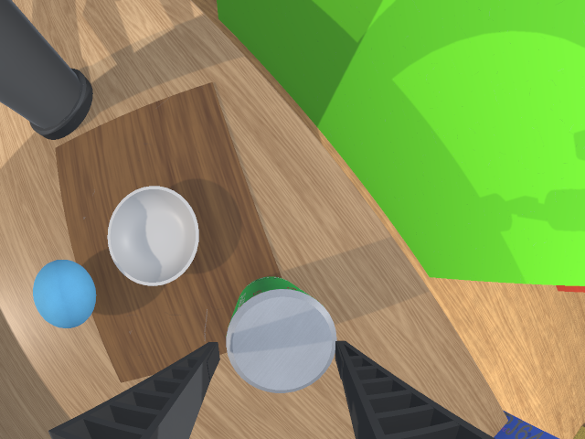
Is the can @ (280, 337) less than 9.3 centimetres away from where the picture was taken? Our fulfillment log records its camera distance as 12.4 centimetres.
no

